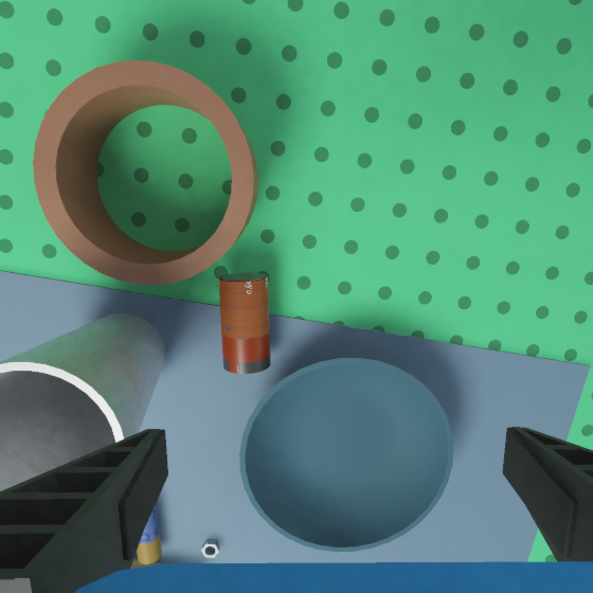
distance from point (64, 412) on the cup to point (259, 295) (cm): 11.2
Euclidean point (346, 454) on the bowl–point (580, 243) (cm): 18.2
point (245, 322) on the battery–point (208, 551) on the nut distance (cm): 16
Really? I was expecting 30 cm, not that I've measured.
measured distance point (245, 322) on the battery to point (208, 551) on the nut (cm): 16
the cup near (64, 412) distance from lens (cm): 23.5
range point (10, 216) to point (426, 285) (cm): 23.1
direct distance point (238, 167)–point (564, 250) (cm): 19.1
